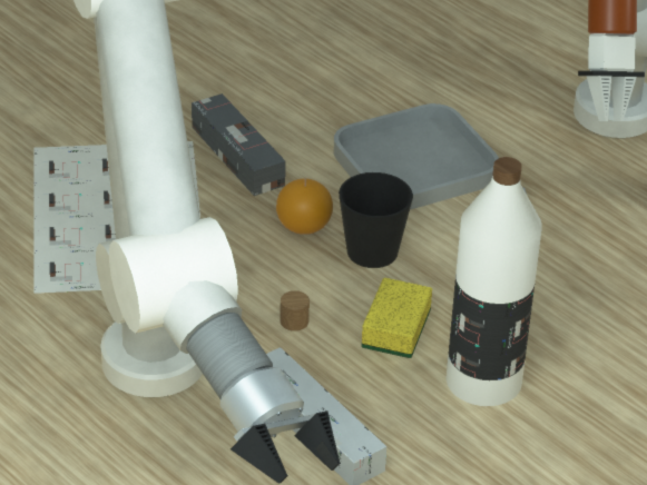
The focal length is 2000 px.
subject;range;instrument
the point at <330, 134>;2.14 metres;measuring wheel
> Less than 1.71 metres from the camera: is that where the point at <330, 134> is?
No.
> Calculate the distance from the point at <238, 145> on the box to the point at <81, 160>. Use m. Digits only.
0.17
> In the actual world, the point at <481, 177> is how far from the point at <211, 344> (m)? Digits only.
0.63
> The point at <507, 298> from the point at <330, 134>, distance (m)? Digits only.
0.46
